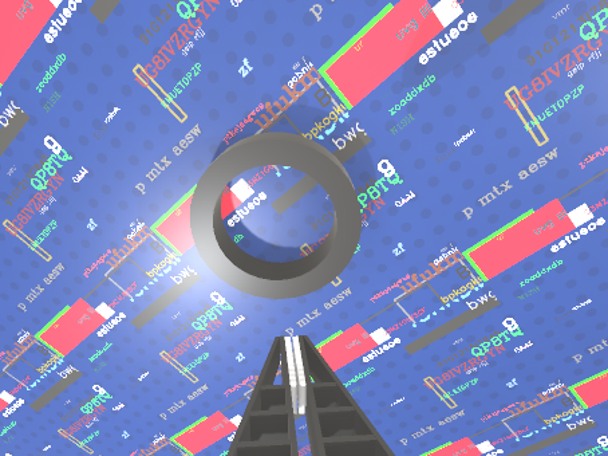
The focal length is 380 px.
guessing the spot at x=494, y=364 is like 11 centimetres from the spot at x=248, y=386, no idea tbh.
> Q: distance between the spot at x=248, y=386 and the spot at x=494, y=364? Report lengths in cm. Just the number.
19.5
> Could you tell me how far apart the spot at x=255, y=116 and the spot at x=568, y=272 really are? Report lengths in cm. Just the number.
23.2
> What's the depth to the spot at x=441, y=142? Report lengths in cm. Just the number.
23.5
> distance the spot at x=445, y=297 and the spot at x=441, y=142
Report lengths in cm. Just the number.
11
